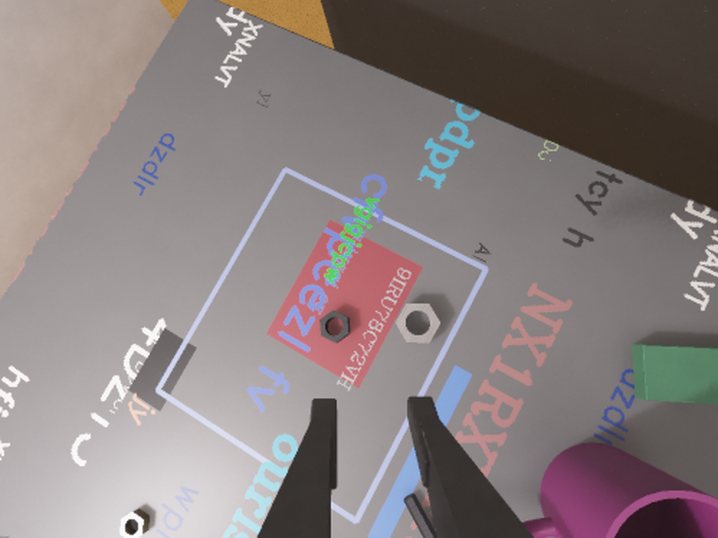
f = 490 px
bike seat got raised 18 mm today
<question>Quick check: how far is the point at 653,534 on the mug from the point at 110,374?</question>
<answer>371 mm.</answer>
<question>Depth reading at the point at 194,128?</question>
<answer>382 mm.</answer>
